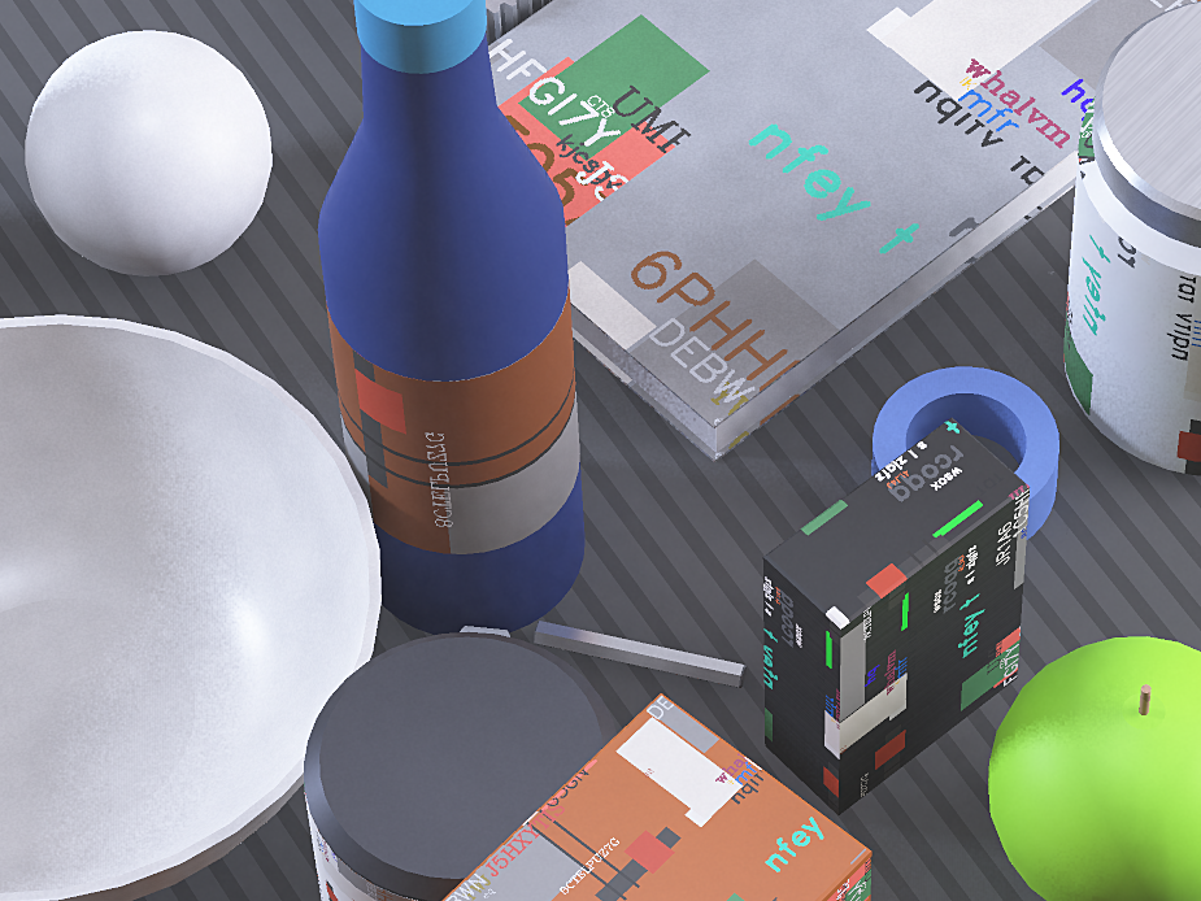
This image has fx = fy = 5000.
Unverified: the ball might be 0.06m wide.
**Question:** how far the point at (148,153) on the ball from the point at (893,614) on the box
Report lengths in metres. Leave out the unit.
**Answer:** 0.25

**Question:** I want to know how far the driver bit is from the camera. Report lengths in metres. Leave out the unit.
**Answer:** 1.3

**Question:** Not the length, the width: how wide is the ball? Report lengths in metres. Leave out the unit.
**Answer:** 0.07

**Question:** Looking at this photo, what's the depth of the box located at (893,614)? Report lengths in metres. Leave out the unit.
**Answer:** 1.22

